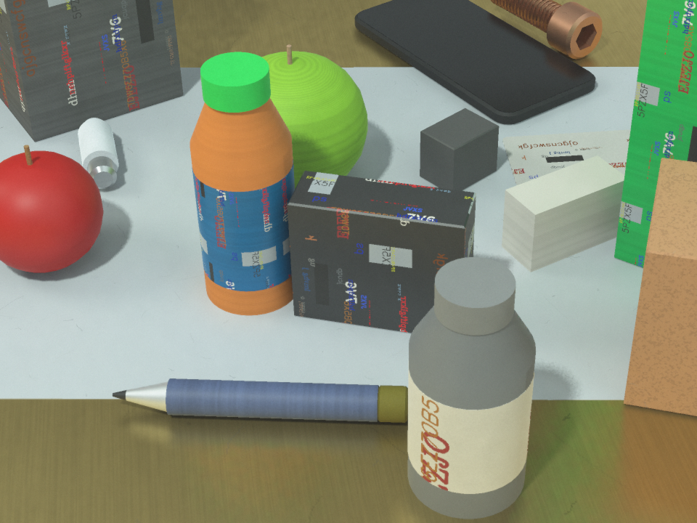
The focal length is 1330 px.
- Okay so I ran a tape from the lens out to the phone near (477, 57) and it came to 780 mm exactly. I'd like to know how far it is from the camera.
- 780 mm
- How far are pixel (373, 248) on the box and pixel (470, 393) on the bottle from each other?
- ~119 mm
